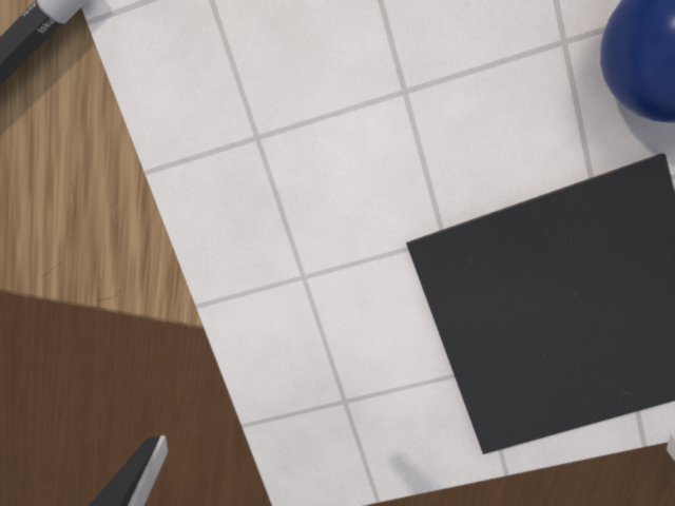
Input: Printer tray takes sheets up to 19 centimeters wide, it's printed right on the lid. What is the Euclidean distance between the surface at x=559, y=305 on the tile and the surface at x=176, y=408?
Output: 121.2 centimeters
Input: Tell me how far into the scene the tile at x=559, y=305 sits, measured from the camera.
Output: 19 centimeters
